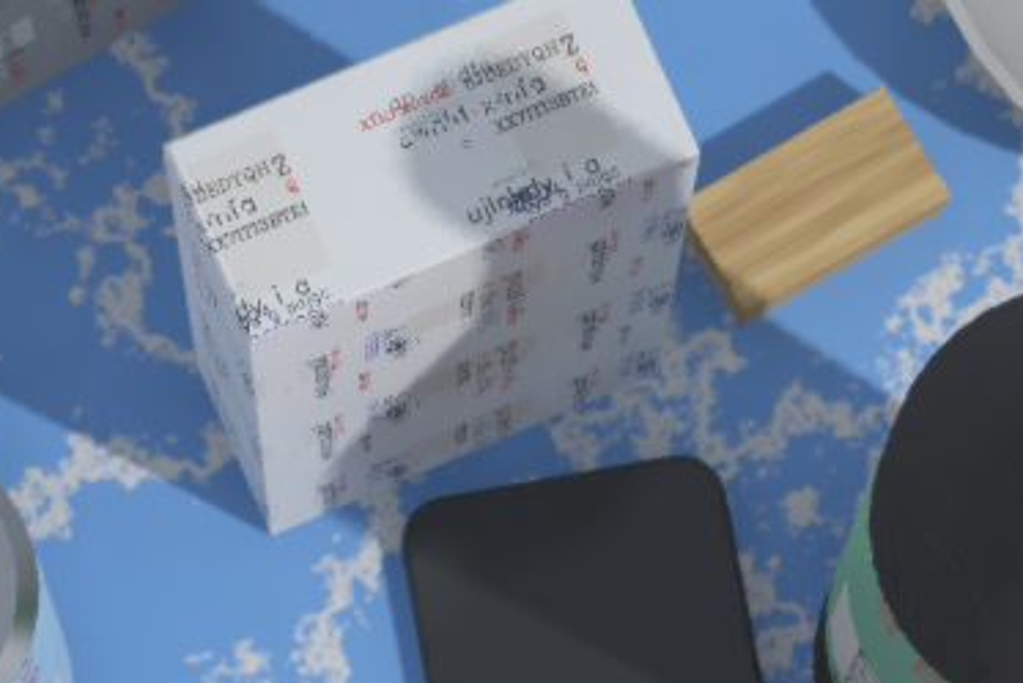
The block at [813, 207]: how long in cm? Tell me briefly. Roughly 5.3 centimeters.
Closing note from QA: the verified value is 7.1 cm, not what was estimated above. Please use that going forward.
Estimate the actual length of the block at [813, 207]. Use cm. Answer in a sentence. The stated value is 7.1 centimeters.
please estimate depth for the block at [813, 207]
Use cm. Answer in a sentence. The depth is 164.8 centimeters.
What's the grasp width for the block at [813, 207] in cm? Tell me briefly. 4 centimeters wide.
